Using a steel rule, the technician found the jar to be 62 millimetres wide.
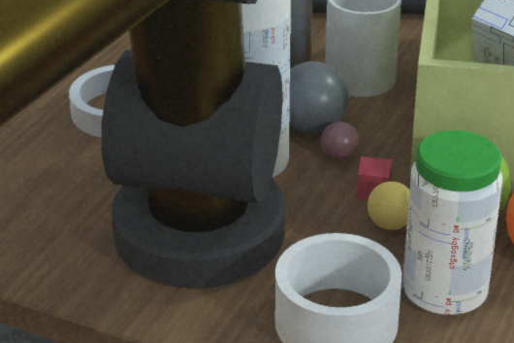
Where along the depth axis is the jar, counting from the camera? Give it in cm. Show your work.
Real size: about 6.2 cm (given)
Endpoints: (407, 219), (495, 225)
Size in the image = sqrt((495 - 407)^2 + (225 - 219)^2) = 88 px
Focal length: about 1200 px
Depth = focal length * real size / size in the image = 1200 * 6.2 / 88 = 84.5 cm
